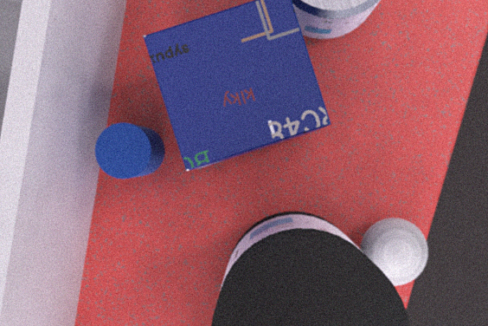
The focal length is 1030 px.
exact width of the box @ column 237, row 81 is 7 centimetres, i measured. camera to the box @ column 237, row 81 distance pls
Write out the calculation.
Physical span = 7.0 cm (your figure)
Edge pixels: (165, 104), (309, 57)
Apparent span = sqrt((309 - 165)^2 + (104 - 57)^2) = 151 px
Distance = focal length * physical span / apparent span = 1030 * 7.0 / 151 = 47.7 cm
